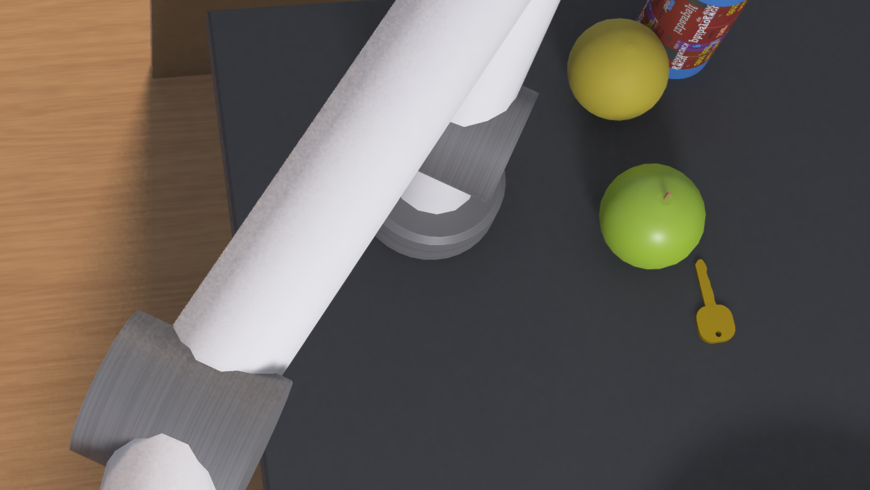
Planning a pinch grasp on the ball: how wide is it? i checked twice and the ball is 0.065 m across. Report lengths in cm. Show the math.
True size ≈ 6.5 cm, as given
Answer: 6.5 cm
